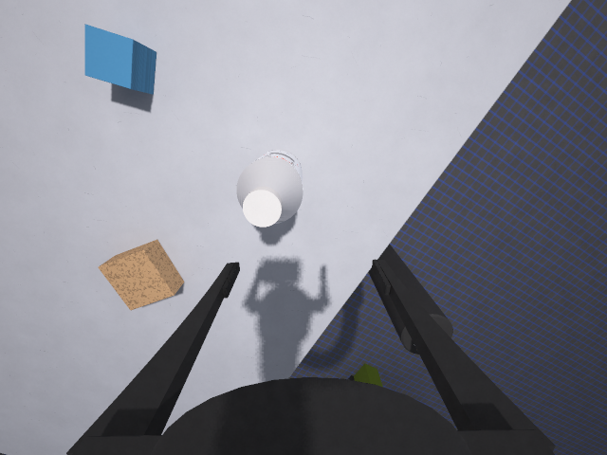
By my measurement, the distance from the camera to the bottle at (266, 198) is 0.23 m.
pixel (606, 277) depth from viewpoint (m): 1.551
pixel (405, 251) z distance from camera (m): 1.475
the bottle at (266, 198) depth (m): 0.23
